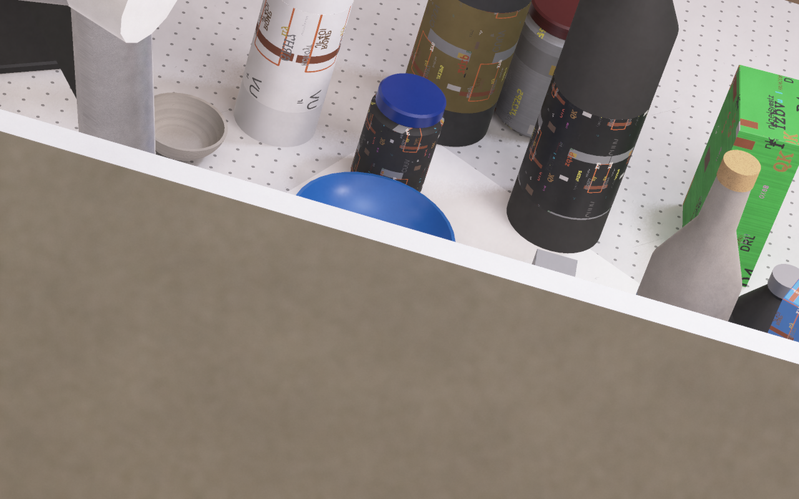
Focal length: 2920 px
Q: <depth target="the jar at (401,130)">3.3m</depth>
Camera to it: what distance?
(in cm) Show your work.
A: Depth ≈ 330.0 cm (given)
So the depth is 330.0 cm.
